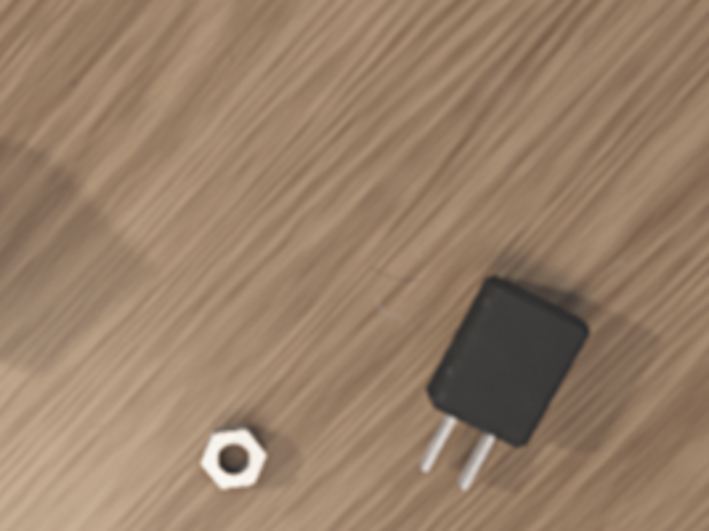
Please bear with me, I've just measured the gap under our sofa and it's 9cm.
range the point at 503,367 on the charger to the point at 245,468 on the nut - 8cm
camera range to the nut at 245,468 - 38cm
